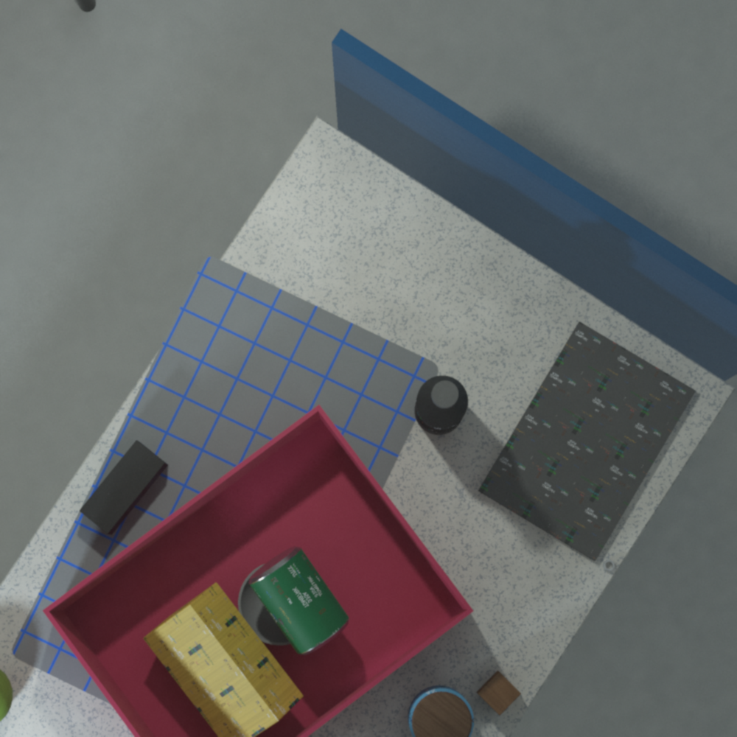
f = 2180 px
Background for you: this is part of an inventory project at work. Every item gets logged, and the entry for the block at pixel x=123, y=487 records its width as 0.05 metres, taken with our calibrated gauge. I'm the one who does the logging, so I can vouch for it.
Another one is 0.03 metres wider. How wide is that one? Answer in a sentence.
It works out to 0.08 metres.
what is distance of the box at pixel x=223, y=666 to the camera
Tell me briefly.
Depth: 2.7 metres.
